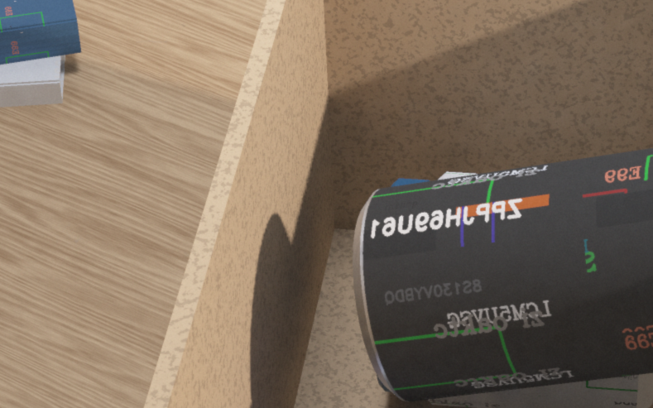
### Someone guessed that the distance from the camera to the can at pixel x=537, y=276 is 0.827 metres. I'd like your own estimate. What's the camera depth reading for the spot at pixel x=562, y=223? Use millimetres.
It's roughly 703 mm from the lens.

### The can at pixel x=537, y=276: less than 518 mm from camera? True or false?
False

